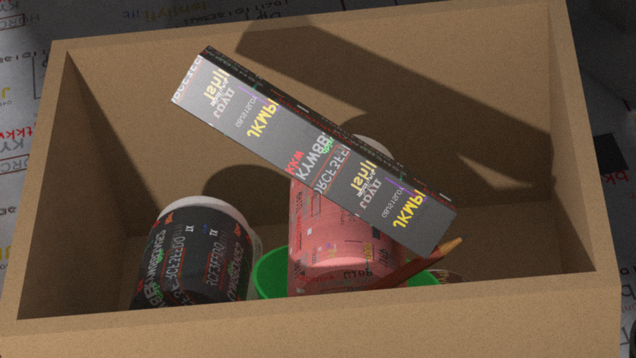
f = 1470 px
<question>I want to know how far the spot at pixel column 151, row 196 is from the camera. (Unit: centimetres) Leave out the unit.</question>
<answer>126</answer>
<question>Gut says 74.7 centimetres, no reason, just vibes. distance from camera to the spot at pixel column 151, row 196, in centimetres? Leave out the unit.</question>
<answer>126</answer>
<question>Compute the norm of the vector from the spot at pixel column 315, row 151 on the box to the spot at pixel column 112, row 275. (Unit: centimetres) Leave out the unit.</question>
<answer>30.6</answer>
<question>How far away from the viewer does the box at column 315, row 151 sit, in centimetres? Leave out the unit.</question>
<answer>99.4</answer>
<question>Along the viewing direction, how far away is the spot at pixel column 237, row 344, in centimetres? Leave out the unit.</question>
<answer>94.7</answer>
